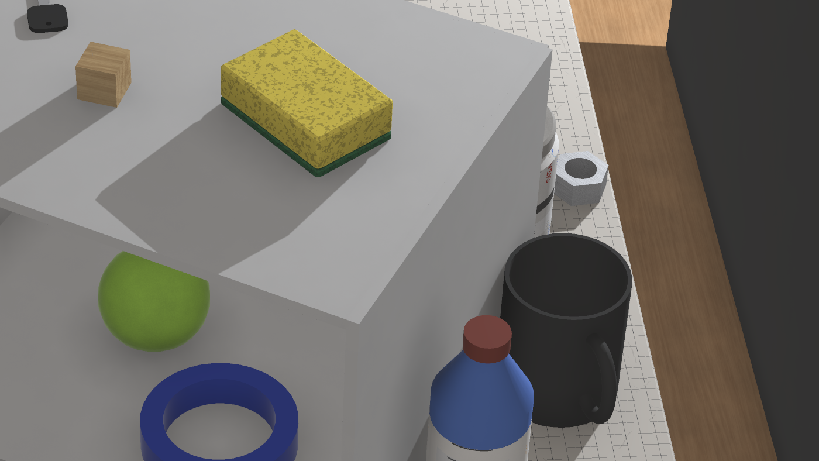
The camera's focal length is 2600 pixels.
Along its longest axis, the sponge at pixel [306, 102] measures 10cm.
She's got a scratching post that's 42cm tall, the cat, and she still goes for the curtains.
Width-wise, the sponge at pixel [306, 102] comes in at 7cm.
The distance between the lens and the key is 172cm.
